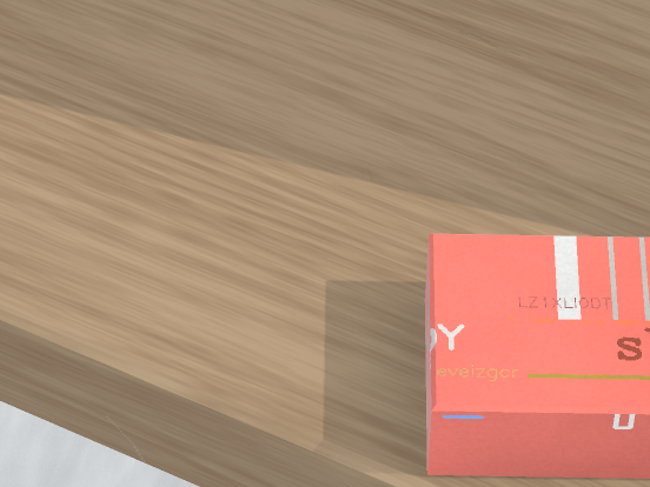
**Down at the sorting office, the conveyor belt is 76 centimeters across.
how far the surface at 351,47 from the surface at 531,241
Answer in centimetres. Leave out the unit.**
7.8

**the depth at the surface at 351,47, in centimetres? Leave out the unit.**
57.5

